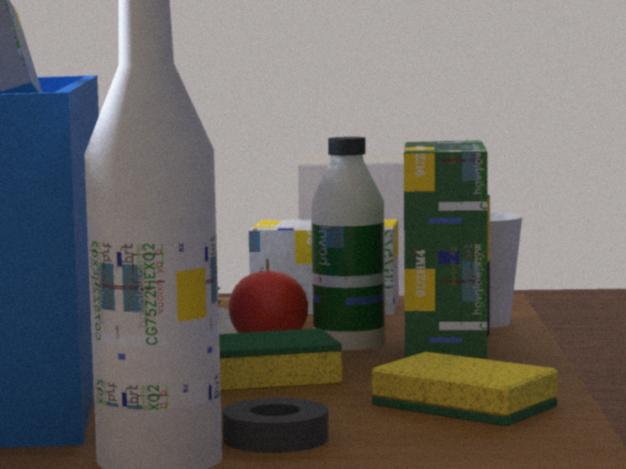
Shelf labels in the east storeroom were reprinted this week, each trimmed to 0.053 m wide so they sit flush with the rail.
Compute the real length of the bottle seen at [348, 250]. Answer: The true length of the bottle seen at [348, 250], not its pixel size, is 0.169 m.
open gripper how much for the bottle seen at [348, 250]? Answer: Measured across, the bottle seen at [348, 250] comes to 0.057 m.
